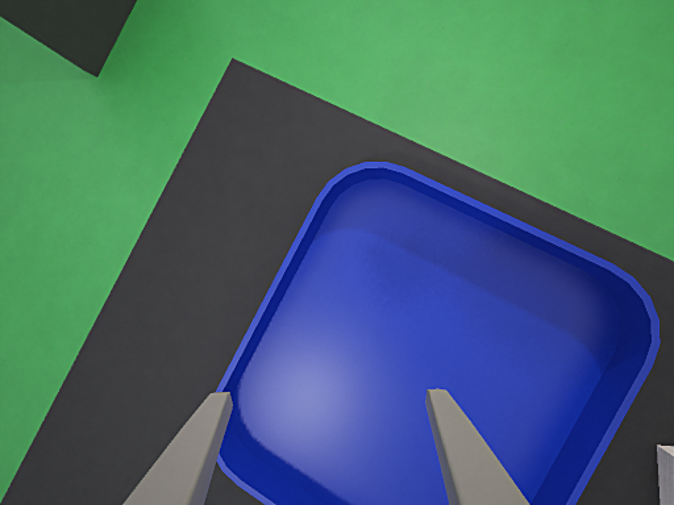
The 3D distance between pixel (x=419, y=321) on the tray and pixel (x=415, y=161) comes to 12.4 cm.
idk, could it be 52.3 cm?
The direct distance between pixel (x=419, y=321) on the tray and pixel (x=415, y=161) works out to 12.4 cm.
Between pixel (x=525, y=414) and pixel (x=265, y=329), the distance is 20.1 cm.
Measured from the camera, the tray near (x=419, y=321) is 26.7 cm away.
